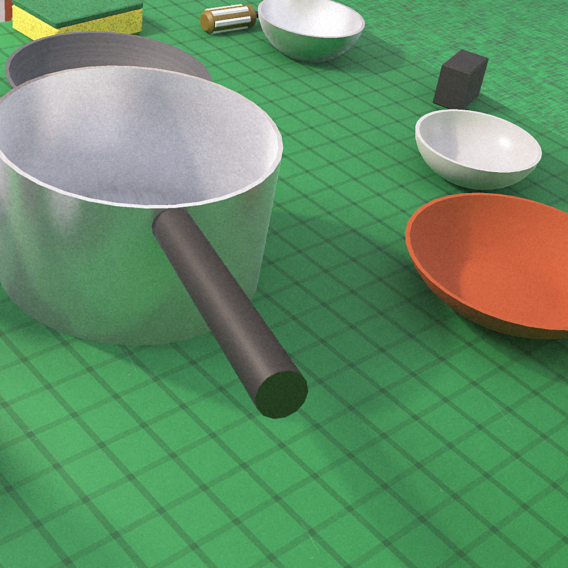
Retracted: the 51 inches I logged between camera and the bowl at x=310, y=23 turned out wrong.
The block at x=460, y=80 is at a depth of 34.1 inches.
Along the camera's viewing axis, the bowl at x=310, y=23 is 38 inches out.
